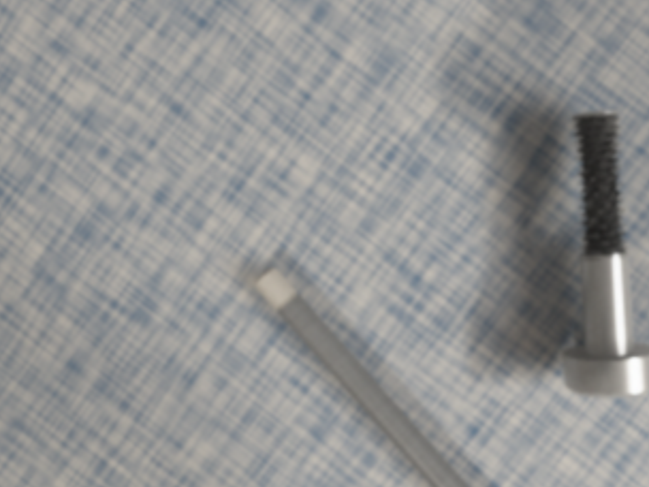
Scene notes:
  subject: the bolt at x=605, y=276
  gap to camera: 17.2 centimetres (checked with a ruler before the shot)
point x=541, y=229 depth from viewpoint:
19.1 centimetres
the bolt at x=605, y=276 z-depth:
17.2 centimetres
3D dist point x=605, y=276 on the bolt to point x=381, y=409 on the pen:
6.6 centimetres
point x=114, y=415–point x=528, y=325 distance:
11.4 centimetres
